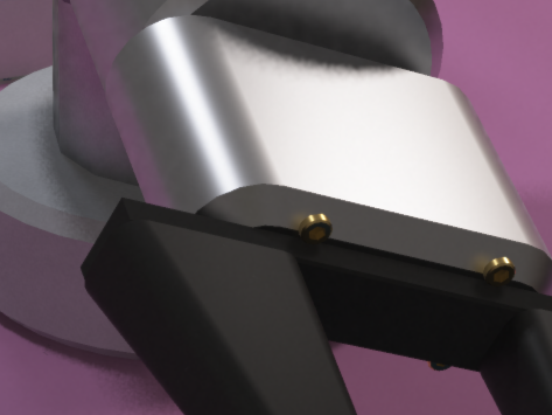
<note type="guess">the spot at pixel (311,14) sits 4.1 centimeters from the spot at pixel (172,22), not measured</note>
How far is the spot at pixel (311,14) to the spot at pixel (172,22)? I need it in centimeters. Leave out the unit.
2.6
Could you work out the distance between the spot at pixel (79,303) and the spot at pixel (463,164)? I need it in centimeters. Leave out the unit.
23.9
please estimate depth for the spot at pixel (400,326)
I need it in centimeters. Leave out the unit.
45.8
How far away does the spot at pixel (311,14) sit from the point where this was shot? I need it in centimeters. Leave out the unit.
48.7
